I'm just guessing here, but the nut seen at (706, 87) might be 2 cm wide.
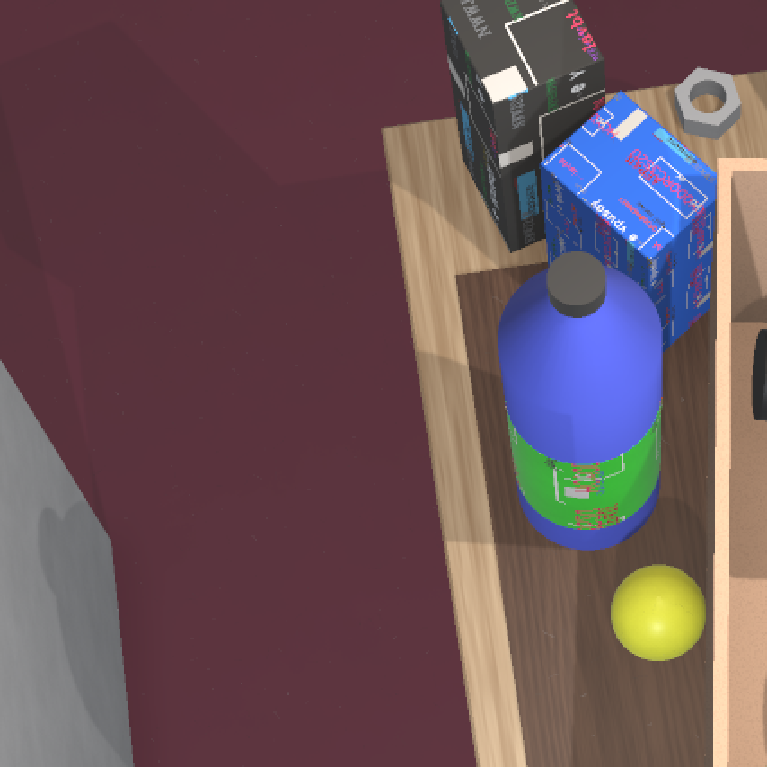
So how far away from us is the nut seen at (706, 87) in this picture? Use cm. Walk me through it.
True size ≈ 4.3 cm
Endpoints: (673, 96), (738, 110)
Size in the image = √((738 − 673)² + (110 − 96)²) = 66 px
Focal length ≈ 2600 px
Depth = focal length × true size ÷ size in the image = 2600 × 4.3 ÷ 66 = 169.4 cm
